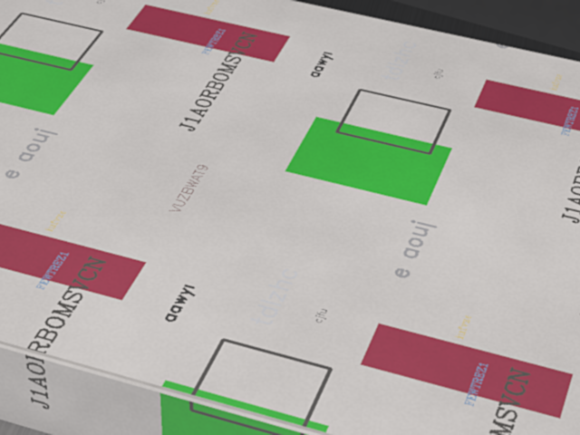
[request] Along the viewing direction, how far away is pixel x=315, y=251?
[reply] 37.3 centimeters
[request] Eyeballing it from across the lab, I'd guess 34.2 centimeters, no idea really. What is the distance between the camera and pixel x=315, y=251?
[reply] 37.3 centimeters
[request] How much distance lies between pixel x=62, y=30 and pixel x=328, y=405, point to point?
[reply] 16.3 centimeters
